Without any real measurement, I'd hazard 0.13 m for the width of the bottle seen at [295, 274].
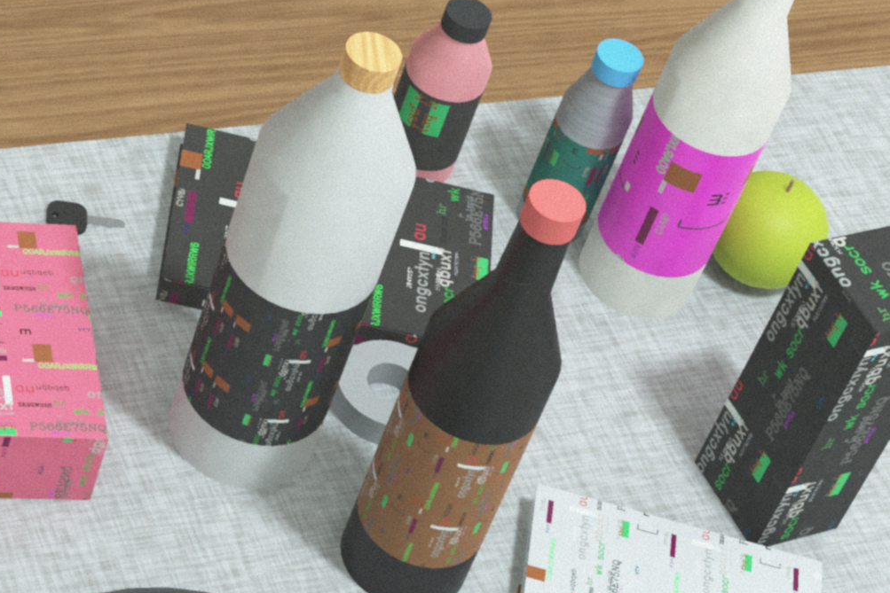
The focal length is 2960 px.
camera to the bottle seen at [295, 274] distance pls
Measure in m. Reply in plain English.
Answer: The range from the camera to the bottle seen at [295, 274] is 1.6 m.
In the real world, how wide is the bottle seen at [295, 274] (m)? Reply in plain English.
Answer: The bottle seen at [295, 274] measures 0.09 m across.
